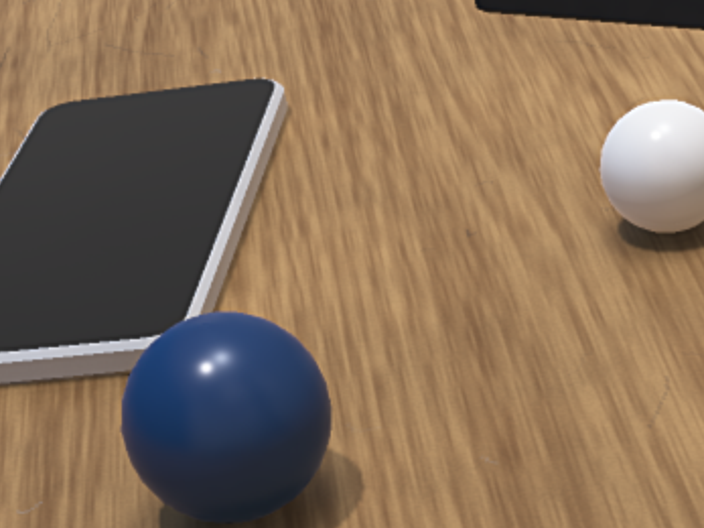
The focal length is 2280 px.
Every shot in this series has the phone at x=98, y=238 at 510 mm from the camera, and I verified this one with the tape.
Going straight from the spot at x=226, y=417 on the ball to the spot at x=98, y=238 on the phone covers 132 mm.
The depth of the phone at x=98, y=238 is 510 mm.
